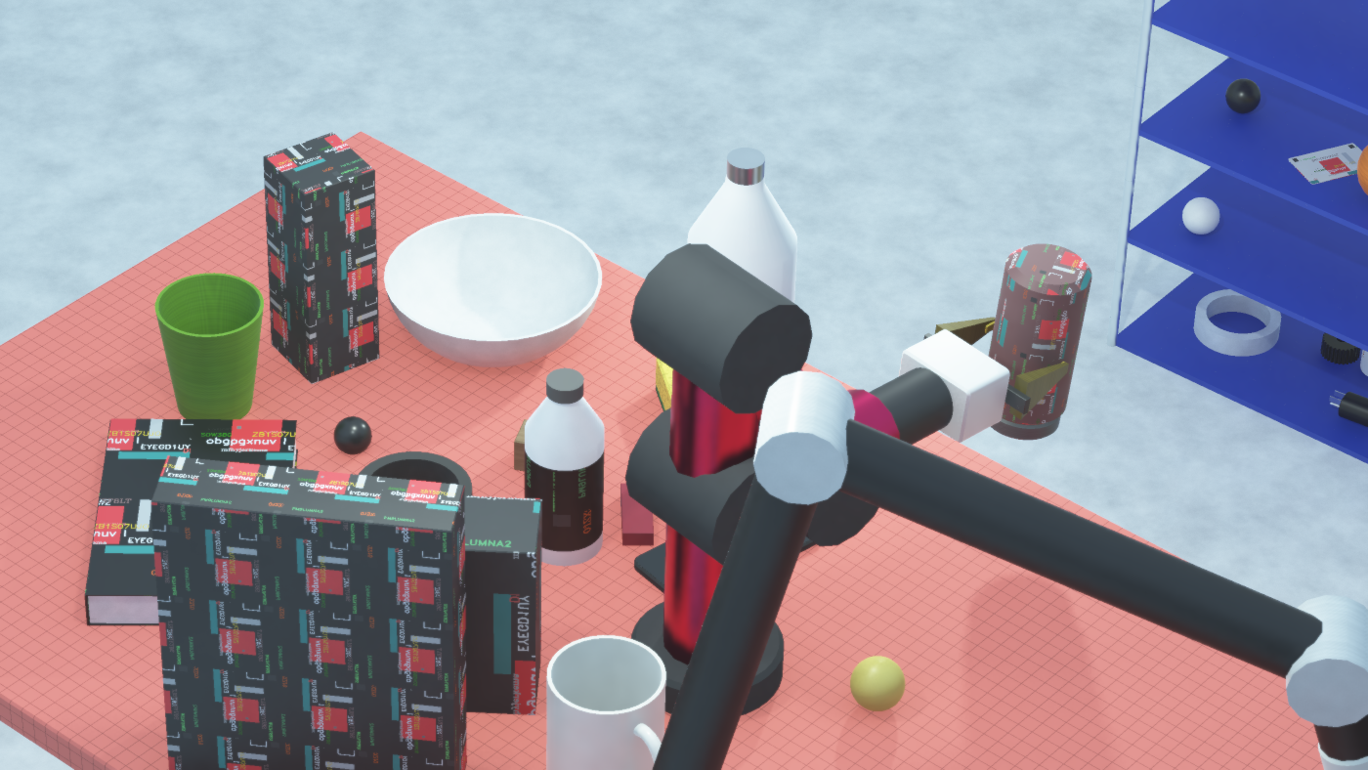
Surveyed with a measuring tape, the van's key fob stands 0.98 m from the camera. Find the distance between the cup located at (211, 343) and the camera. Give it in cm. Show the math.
Real size ≈ 12.3 cm
Edges: (209, 273), (209, 418)
Size in the image = 418 - 273 = 145 px
Focal length ≈ 4140 px
Depth = focal length × real size / size in the image = 4140 × 12.3 / 145 = 351.2 cm
